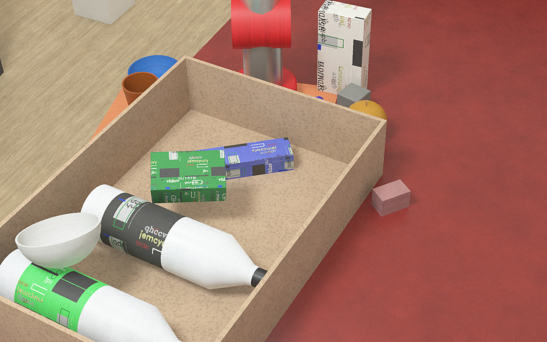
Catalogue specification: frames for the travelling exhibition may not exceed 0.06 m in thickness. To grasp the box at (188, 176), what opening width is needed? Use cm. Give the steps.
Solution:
Distance ≈ 144.5 cm
Opposite edges: (187, 150), (188, 201)
Span in the image = √((188 − 187)² + (201 − 150)²) = 51 px
Focal length ≈ 910 px
Actual span = distance × span in the image ÷ focal length = 144.5 × 51 ÷ 910 = 8.1 cm
